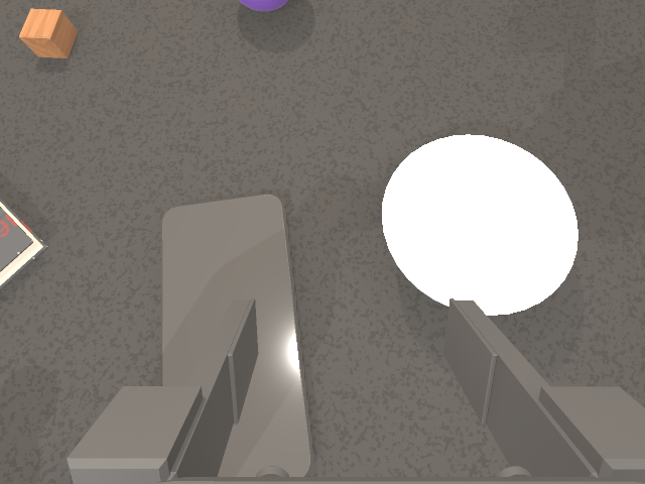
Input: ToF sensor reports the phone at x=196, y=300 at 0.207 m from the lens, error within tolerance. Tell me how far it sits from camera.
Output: 0.207 m
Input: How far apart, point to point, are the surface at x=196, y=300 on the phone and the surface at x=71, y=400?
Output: 0.087 m
